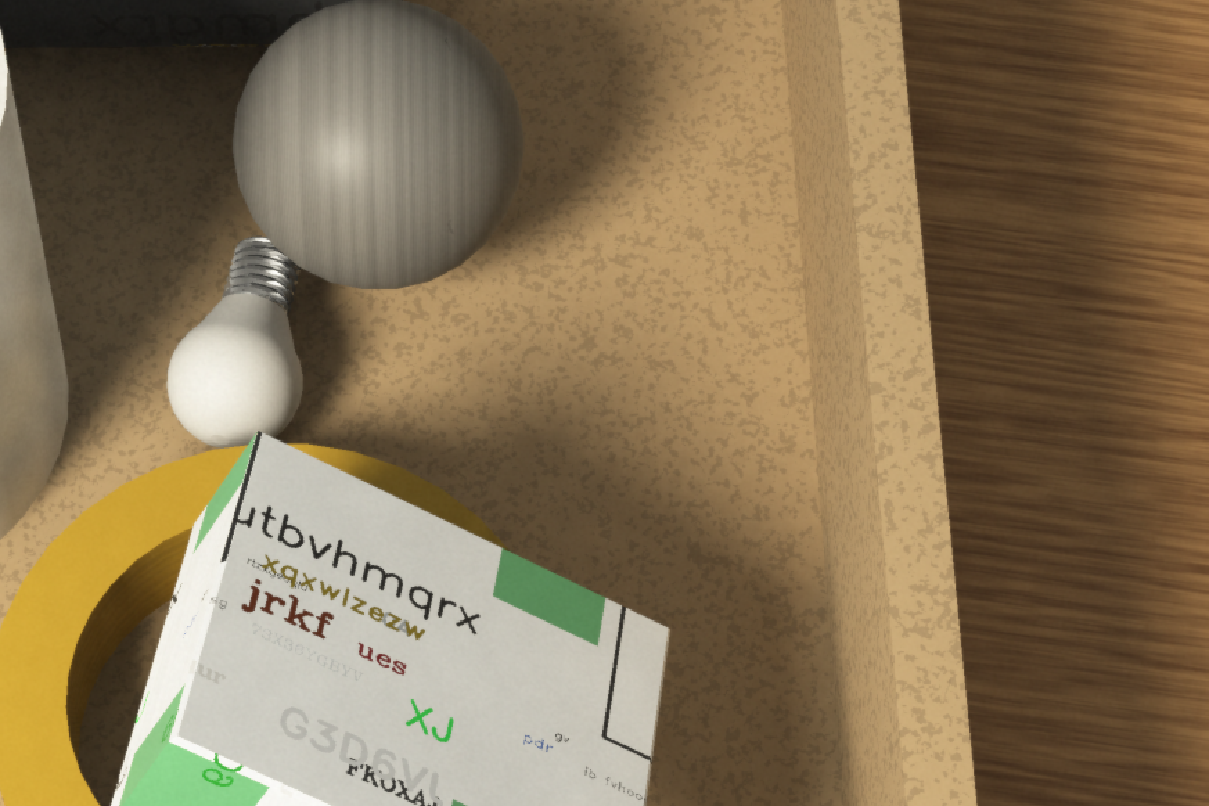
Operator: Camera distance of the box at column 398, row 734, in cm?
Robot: roughly 53.5 centimeters
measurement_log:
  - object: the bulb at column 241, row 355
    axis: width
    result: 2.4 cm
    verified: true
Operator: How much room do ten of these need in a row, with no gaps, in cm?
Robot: 24 centimeters
